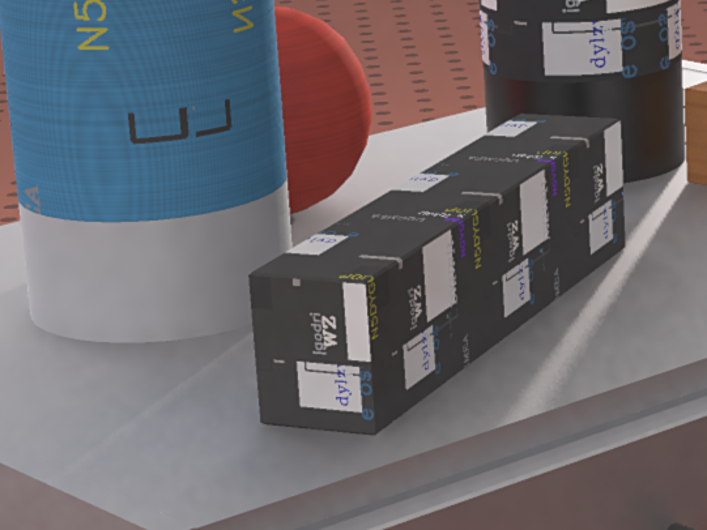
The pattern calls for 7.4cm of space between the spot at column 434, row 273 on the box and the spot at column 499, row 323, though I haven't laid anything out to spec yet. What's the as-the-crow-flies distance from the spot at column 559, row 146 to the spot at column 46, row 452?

About 21.3cm

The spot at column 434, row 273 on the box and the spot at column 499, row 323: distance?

About 5.3cm

